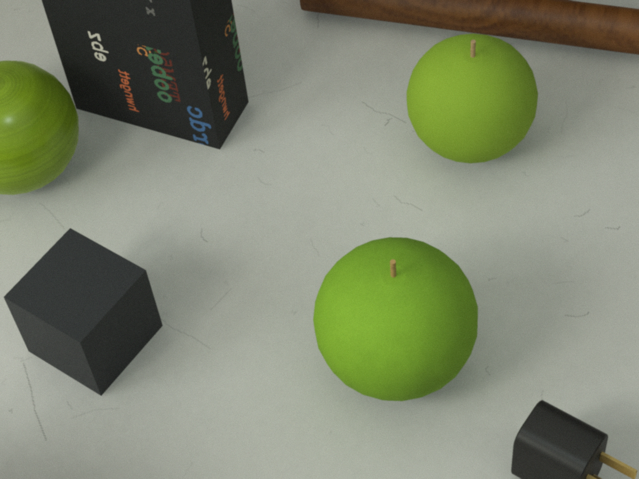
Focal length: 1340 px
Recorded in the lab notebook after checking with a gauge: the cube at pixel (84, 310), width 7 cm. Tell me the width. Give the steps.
Real size = 7.0 cm, as given
No estimate is needed, so the answer is 7.0 cm.
